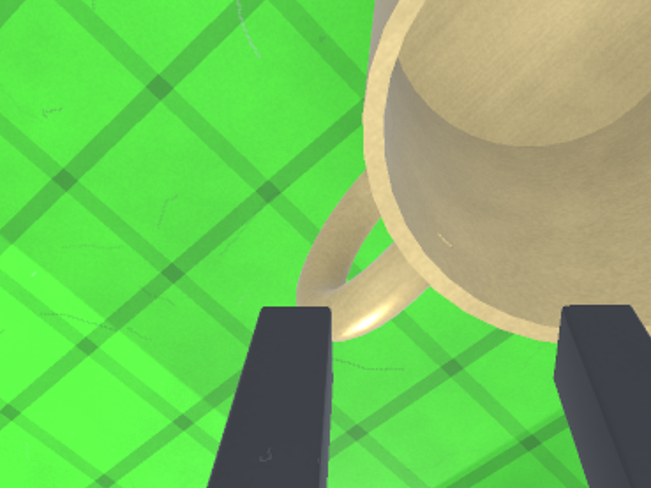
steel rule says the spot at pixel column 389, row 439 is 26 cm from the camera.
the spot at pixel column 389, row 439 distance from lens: 26 cm
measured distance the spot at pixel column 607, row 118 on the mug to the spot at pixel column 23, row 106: 15 cm
